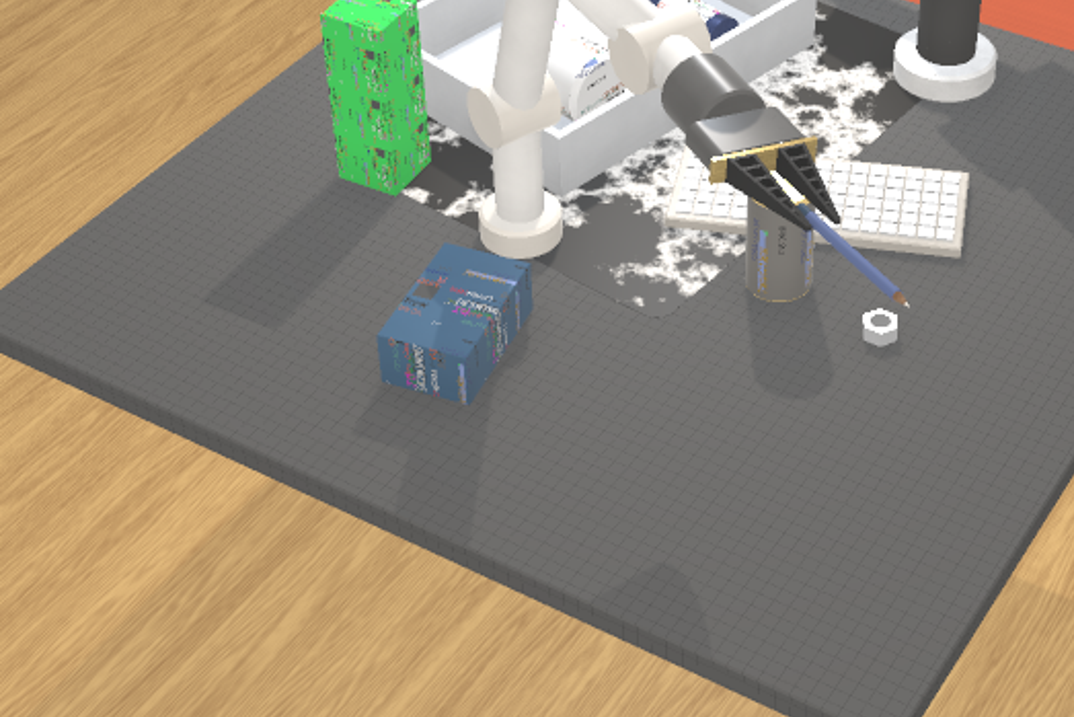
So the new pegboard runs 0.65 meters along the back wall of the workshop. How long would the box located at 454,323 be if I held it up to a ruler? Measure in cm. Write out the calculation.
Depth ≈ 201.6 cm
Edges: (410, 389), (498, 255)
Apparent size = √((498 − 410)² + (389 − 255)²) = 160 px
Focal length ≈ 2130 px
Real size = depth × apparent size / focal length = 201.6 × 160 / 2130 = 15.1 cm
